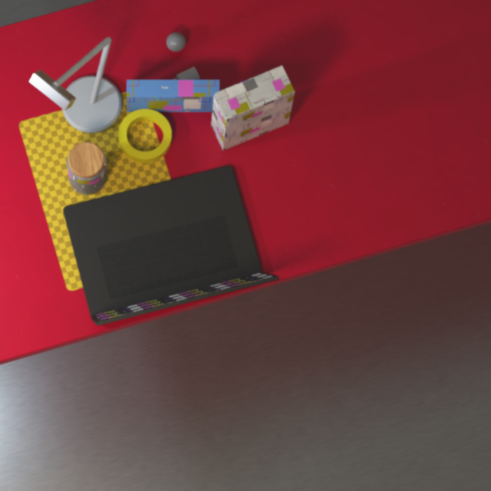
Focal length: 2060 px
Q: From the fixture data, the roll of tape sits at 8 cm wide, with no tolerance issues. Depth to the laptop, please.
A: 308 cm
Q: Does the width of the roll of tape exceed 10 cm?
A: no
